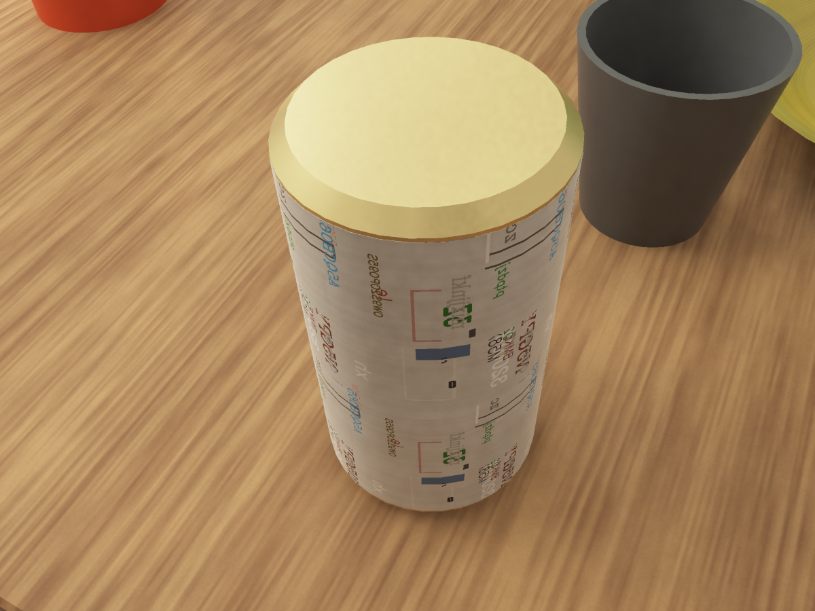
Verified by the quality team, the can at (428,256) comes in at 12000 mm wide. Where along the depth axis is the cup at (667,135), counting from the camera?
249 mm
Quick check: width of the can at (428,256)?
That 12000 mm doesn't fit this picture. I'd estimate 62 mm.
